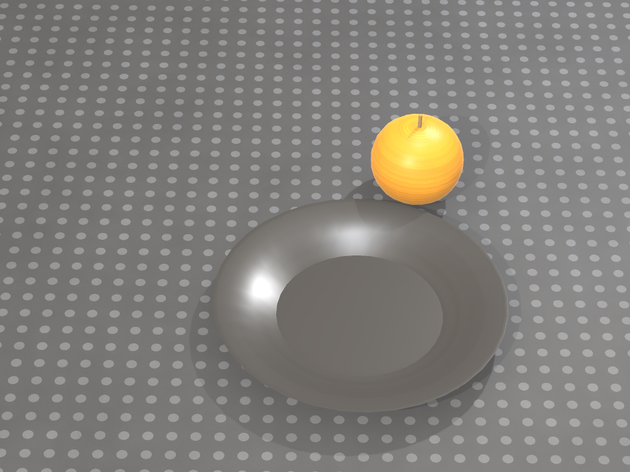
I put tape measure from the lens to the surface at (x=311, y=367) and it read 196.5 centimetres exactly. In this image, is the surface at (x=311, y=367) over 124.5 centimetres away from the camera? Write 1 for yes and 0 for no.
1
